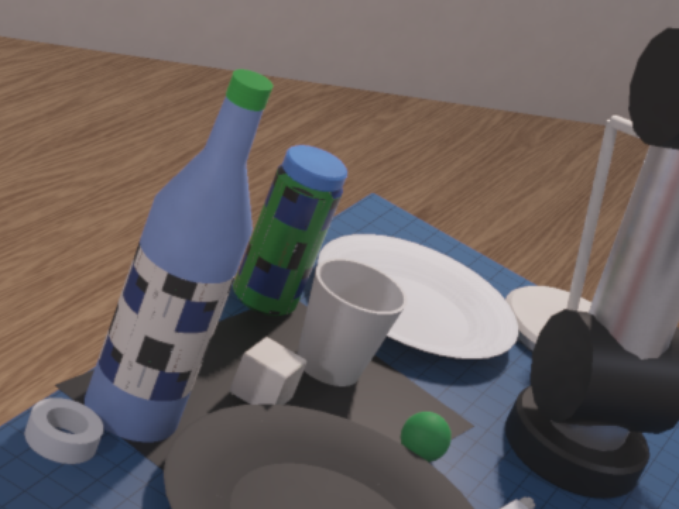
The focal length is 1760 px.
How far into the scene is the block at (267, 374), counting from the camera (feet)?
About 4.7 ft.
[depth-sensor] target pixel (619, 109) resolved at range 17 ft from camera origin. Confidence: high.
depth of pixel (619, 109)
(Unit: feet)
17 ft.
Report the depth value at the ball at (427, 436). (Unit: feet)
About 4.9 ft.
